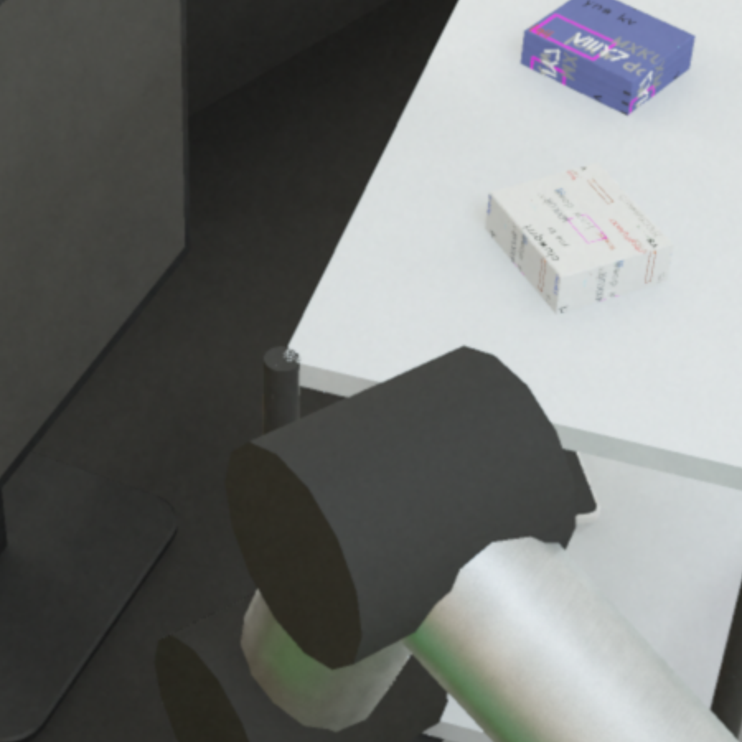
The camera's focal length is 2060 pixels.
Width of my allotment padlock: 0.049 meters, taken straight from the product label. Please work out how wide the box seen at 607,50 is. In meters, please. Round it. 0.1 meters
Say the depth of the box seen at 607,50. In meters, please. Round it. 1.3 meters
